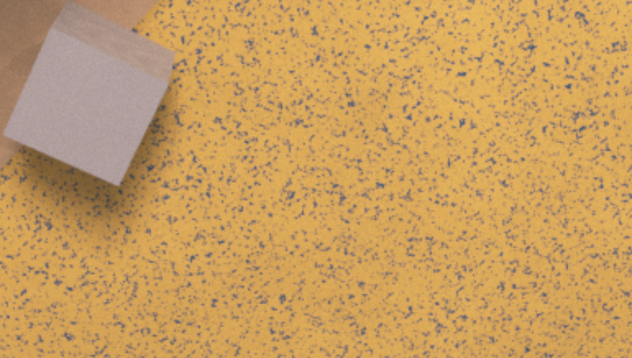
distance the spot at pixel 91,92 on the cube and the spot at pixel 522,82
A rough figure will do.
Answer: 15 centimeters
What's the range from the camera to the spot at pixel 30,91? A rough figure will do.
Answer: 35 centimeters
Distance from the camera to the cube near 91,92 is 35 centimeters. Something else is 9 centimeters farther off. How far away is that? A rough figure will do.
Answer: 44 centimeters
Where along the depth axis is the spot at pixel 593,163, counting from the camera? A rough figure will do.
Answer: 41 centimeters
